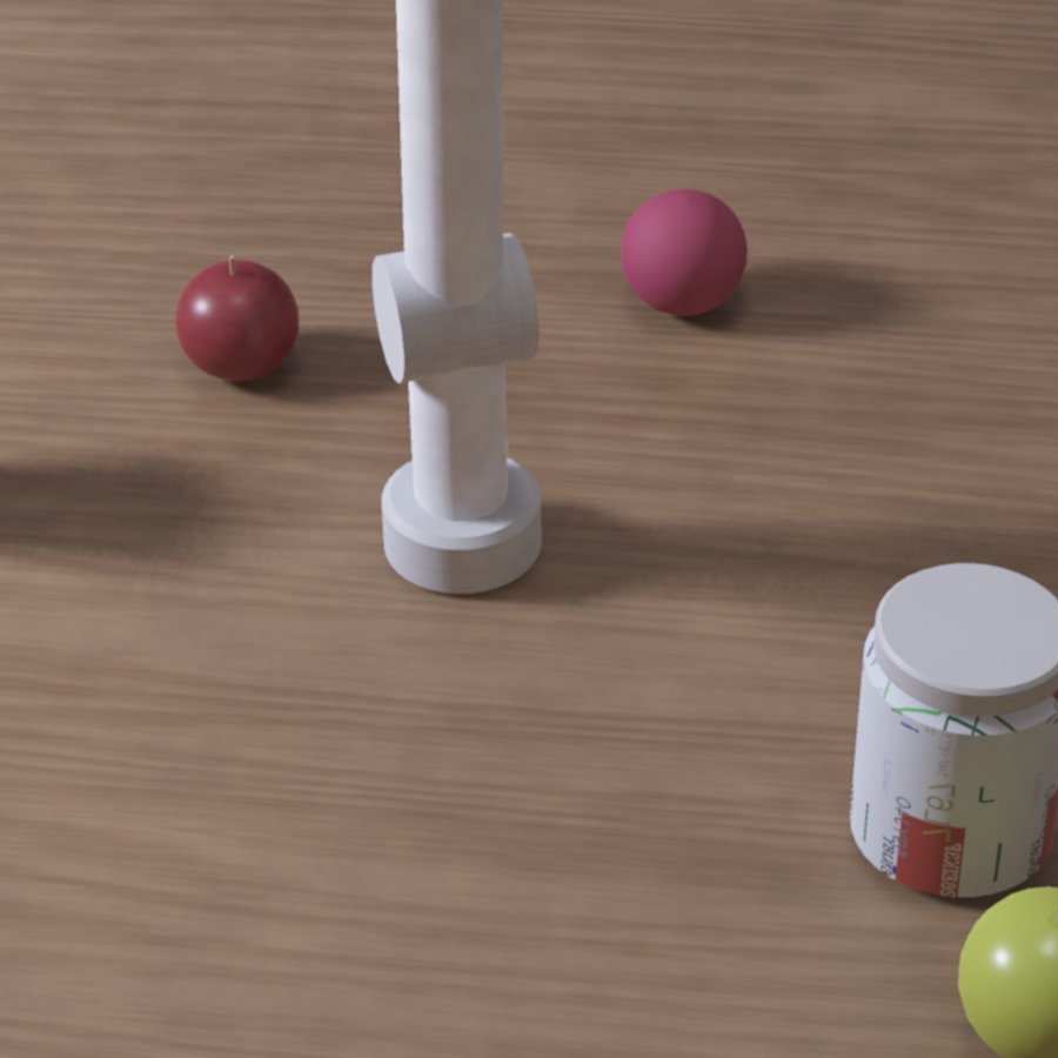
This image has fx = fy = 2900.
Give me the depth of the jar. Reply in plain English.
Relative to the camera, the jar sits at a depth of 114.8 cm.
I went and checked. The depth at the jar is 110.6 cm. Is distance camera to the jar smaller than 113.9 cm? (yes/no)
Yes.
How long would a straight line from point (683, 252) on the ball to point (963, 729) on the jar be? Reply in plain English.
Point (683, 252) on the ball and point (963, 729) on the jar are 40.3 cm apart.
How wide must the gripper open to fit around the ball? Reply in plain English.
For the ball, the width is 6.3 cm.
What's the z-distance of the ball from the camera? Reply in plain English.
The ball is at a depth of 143.6 cm.
